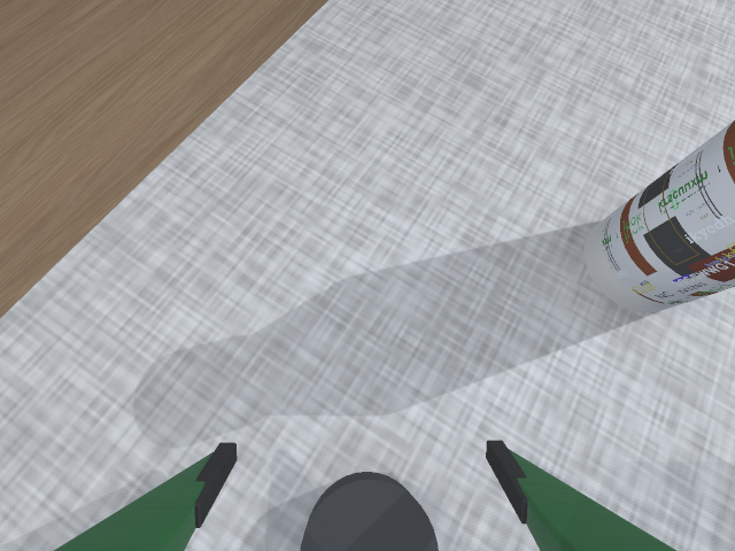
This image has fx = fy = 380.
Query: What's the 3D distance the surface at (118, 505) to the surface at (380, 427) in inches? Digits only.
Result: 4.2
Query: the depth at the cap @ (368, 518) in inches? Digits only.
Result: 5.3
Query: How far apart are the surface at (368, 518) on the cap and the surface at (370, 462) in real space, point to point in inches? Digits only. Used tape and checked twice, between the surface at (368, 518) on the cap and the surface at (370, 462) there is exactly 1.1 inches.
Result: 1.1
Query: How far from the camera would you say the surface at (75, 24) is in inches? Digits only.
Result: 44.6
